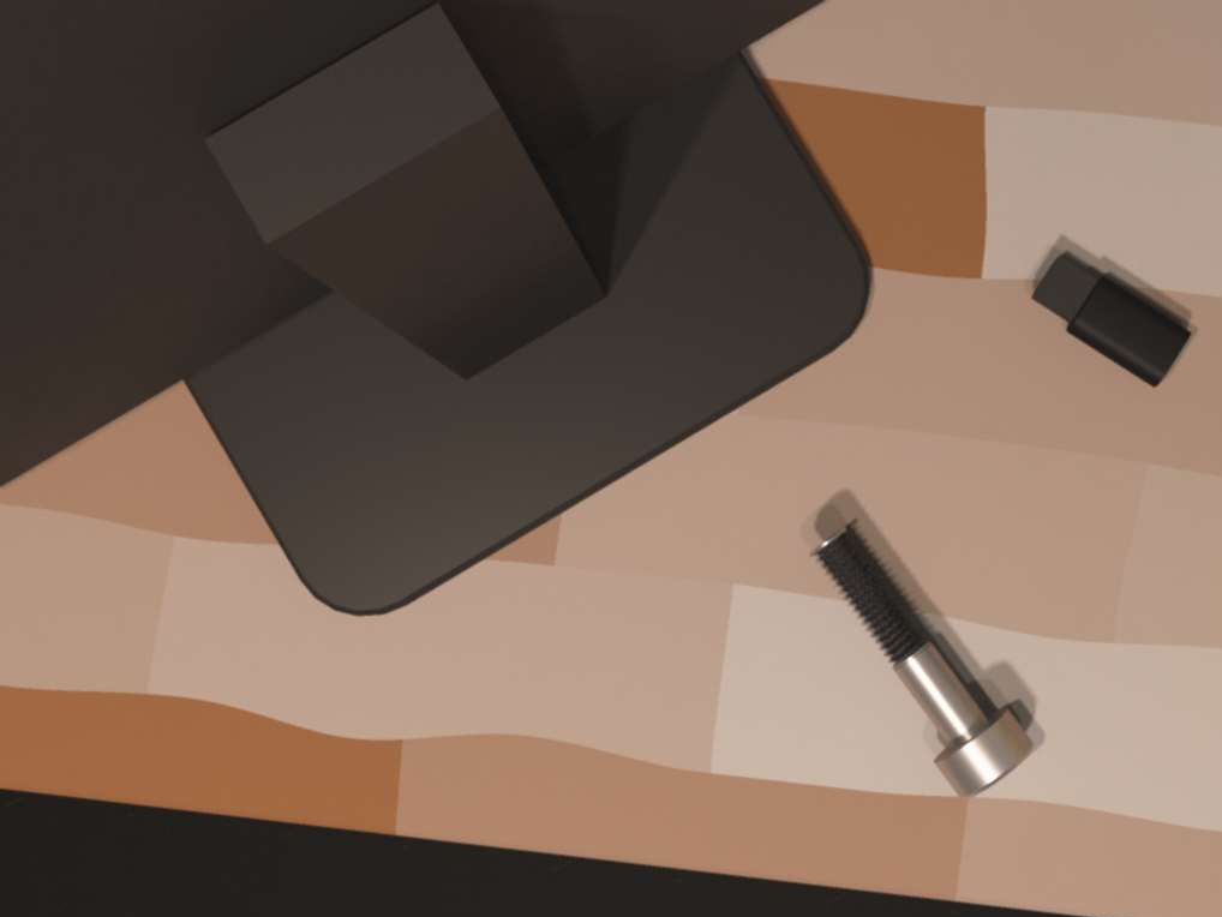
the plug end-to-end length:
5.2 cm
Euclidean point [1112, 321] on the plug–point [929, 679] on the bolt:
13.5 cm
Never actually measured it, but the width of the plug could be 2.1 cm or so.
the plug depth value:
67 cm
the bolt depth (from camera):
65.5 cm
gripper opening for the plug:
2.2 cm
